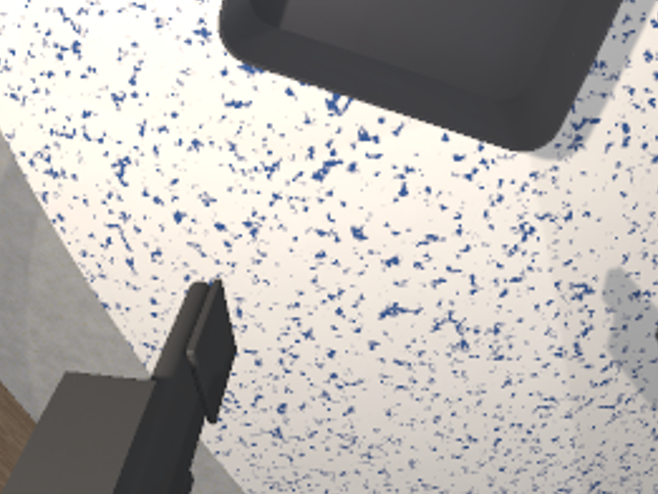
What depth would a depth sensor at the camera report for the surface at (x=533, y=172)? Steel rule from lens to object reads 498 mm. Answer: 498 mm
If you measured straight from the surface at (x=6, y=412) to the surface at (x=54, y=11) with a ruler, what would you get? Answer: roughly 2061 mm
